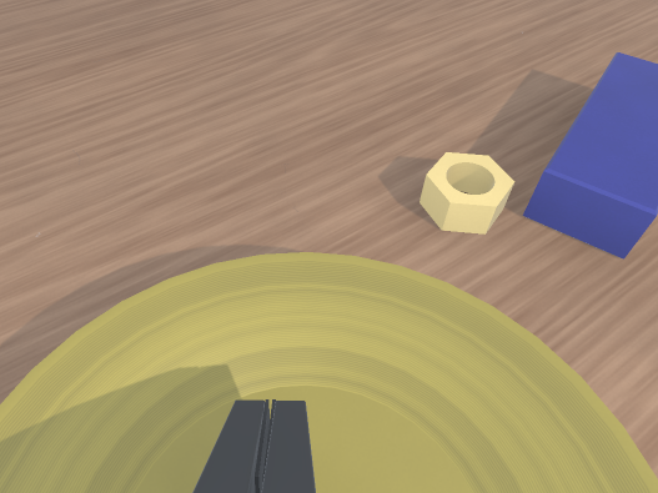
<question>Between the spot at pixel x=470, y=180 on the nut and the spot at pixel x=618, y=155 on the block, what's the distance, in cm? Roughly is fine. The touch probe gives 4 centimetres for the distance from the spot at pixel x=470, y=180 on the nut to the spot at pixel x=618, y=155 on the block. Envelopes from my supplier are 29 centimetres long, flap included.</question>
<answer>4</answer>
